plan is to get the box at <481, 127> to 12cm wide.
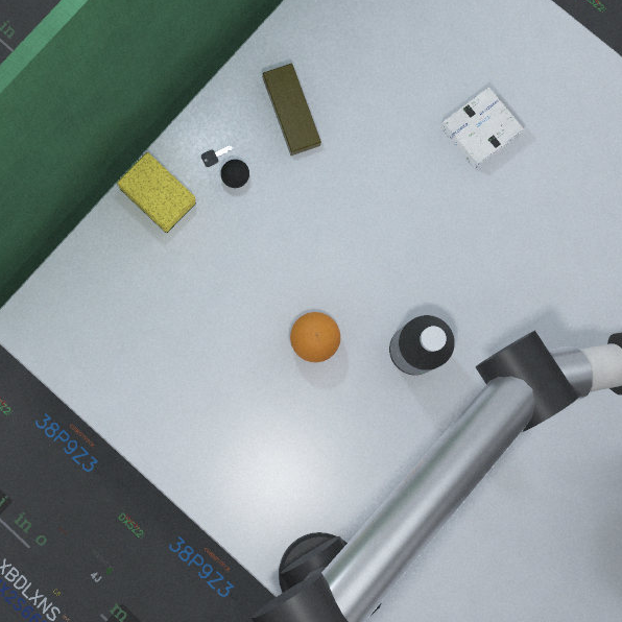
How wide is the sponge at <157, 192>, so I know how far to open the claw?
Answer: approximately 6cm
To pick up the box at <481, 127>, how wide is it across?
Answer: approximately 9cm
